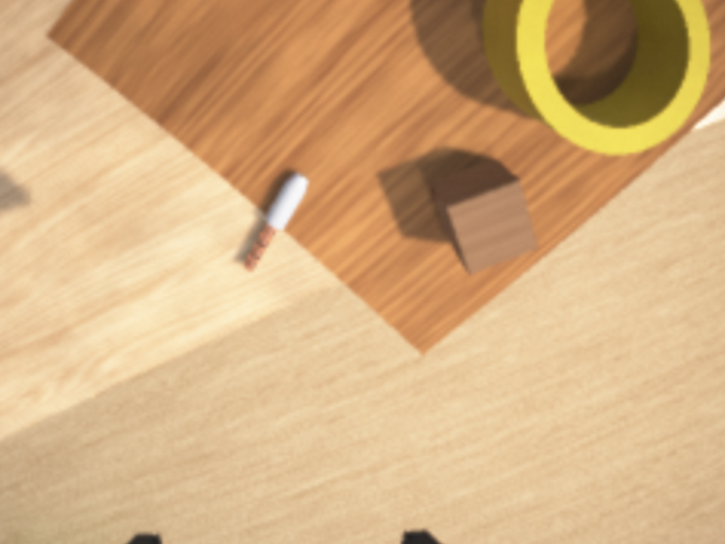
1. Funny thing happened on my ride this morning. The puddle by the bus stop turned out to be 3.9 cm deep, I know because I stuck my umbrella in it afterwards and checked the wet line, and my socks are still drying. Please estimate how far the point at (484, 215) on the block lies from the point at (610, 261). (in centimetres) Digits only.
119.1
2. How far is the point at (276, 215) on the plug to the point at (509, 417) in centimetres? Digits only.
136.5
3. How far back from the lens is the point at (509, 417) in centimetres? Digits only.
153.2
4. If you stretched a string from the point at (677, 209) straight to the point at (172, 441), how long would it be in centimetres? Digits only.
138.2
